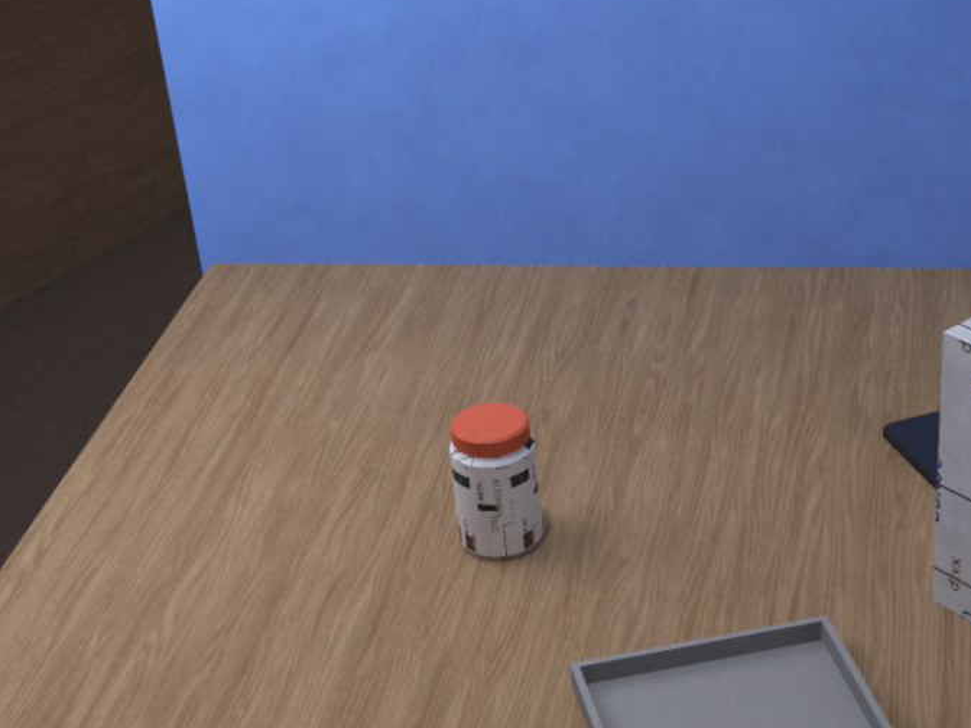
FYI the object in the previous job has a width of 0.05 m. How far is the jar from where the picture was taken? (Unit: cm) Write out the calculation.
Real size ≈ 5.9 cm
Opposite edges: (454, 485), (536, 476)
Size in pixels = √((536 − 454)² + (485 − 476)²) = 82 px
Focal length ≈ 2020 px
Distance = focal length × real size / size in pixels = 2020 × 5.9 / 82 = 145.3 cm
